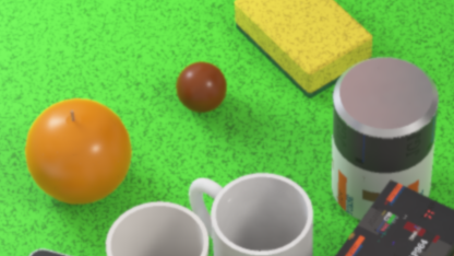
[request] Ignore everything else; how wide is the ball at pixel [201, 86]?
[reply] around 0.04 m
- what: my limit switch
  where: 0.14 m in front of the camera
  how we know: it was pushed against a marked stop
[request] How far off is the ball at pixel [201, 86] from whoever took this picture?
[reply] around 1.34 m
